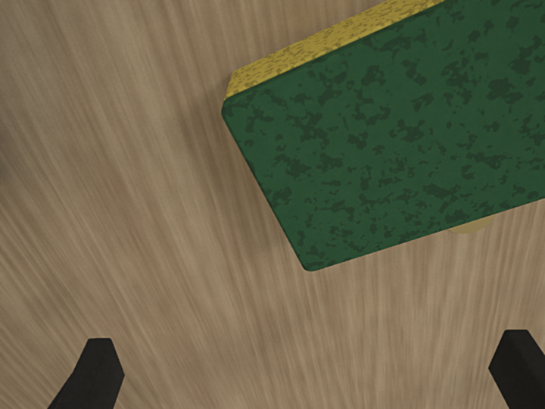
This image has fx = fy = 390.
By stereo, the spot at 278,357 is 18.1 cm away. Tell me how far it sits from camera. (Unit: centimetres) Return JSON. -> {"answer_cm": 18.1}
